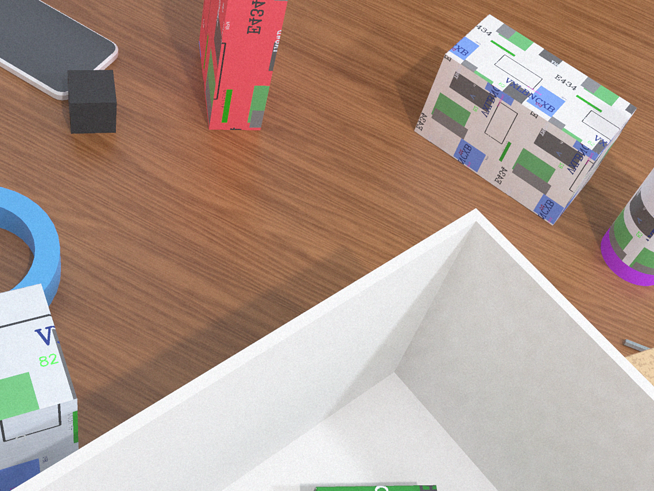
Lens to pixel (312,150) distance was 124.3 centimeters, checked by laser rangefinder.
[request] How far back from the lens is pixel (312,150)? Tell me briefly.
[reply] Based on your figure, 124.3 centimeters.
